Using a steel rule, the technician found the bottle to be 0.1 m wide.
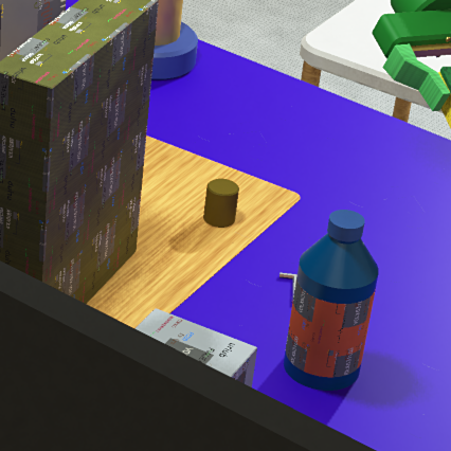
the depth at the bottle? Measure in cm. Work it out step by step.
True size = 10.0 cm (given)
Edges: (294, 292), (371, 307)
Apparent size = sqrt((371 - 294)^2 + (307 - 292)^2) = 78 px
Focal length: about 1740 px
Depth = focal length * true size / apparent size = 1740 * 10.0 / 78 = 223.1 cm
